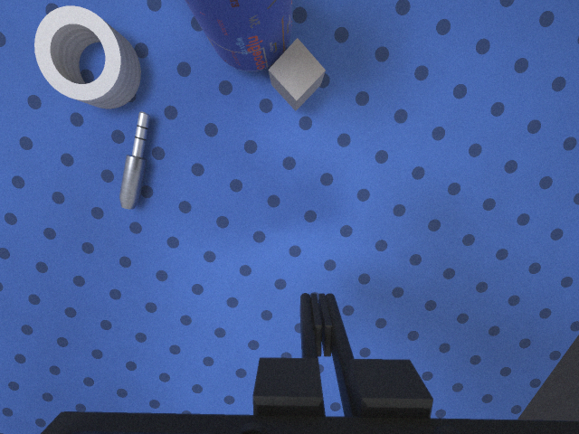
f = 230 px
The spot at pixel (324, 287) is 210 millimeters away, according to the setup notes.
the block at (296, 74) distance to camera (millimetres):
154
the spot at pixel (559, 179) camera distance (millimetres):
192
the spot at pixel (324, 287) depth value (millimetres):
210
